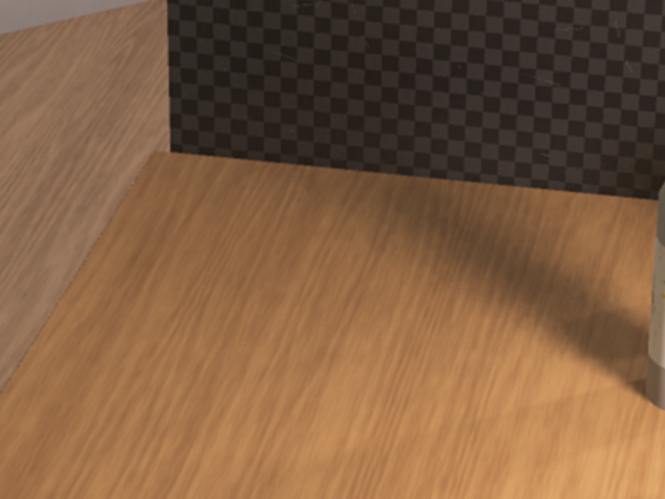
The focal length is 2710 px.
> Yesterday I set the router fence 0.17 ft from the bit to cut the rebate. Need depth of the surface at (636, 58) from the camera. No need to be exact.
The depth is 9 ft.
